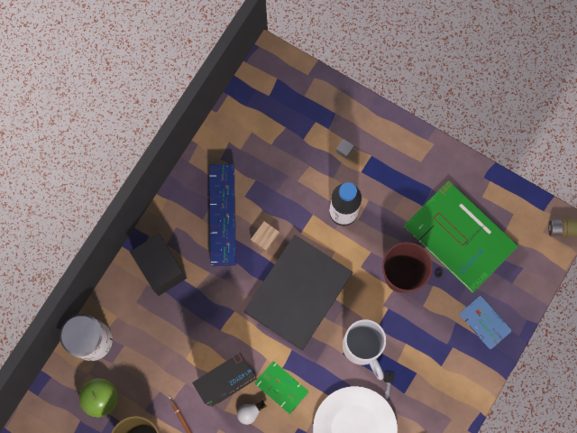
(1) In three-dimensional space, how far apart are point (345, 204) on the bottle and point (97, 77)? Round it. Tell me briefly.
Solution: 1.2 m or so.
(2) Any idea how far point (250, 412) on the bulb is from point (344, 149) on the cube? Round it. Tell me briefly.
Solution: I'd say 0.5 m.
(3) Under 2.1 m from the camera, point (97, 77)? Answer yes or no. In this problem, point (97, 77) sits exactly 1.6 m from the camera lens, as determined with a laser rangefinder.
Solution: Yes.
